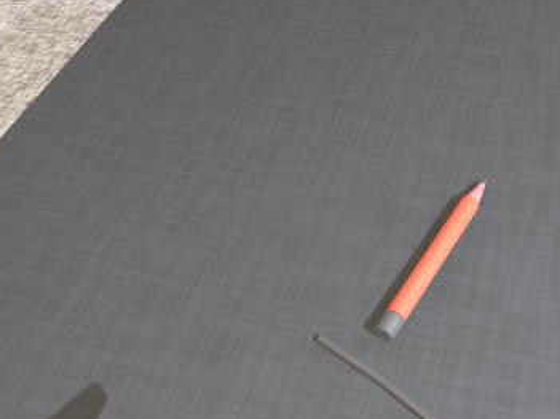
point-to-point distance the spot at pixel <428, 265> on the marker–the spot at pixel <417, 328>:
0.038 m
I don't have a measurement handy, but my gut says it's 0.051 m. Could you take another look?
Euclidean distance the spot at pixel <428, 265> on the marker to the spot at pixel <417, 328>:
0.038 m
